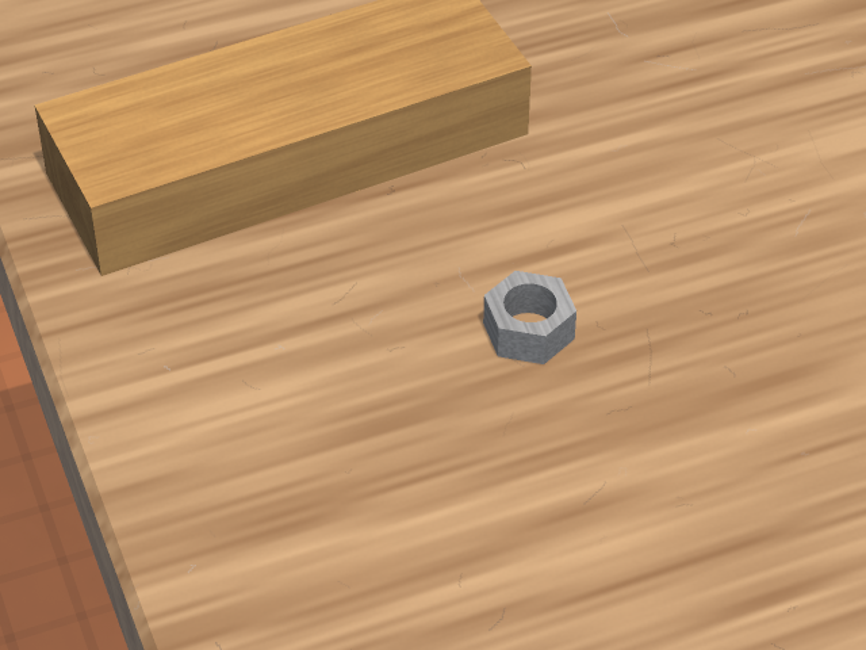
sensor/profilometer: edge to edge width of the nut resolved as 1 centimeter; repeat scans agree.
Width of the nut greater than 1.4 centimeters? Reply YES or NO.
NO
